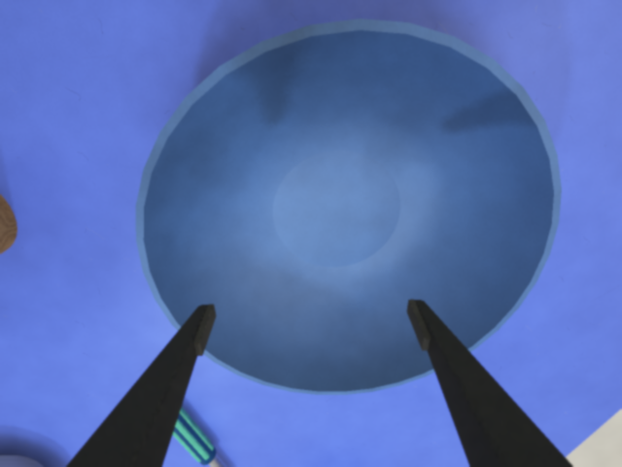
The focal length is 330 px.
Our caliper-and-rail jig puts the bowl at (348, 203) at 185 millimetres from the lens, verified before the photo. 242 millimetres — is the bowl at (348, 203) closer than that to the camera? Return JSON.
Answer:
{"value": true}
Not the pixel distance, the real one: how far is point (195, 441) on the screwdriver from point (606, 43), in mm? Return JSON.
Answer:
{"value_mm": 368}
